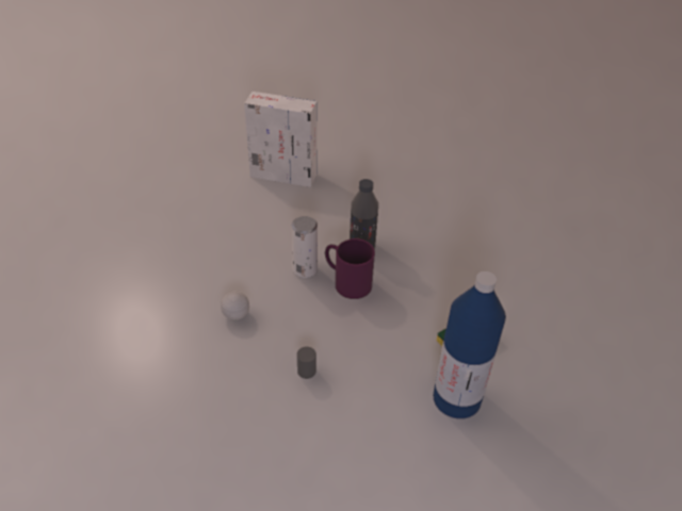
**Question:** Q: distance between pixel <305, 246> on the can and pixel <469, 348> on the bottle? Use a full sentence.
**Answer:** In the real scene, pixel <305, 246> on the can and pixel <469, 348> on the bottle are separated by 44.3 cm, point to point.

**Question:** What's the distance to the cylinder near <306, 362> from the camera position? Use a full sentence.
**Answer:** The camera sees the cylinder near <306, 362> at a depth of 124.2 cm.

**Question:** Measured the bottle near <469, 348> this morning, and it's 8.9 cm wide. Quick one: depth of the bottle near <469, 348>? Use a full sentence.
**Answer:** The z-distance from the camera to the bottle near <469, 348> is 118.2 cm.

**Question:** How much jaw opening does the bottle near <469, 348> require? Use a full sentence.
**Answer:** The width across the bottle near <469, 348> works out to 8.9 cm.

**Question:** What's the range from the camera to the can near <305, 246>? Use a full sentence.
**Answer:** The camera is separated from the can near <305, 246> by 151.5 cm.

